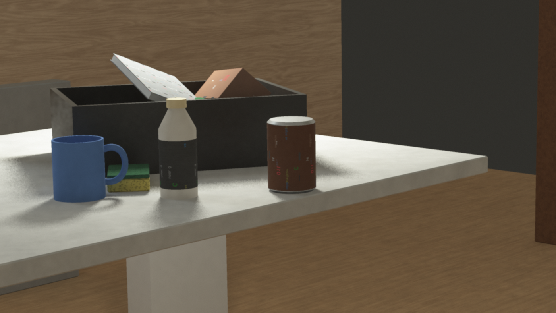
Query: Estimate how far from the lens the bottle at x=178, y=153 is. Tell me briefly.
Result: Maybe 1.84 meters.
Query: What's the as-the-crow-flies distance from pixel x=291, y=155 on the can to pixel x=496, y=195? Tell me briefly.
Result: roughly 4.63 meters
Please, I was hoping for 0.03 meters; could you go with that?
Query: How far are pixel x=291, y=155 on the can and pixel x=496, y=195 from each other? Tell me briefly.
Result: Just about 4.63 meters.
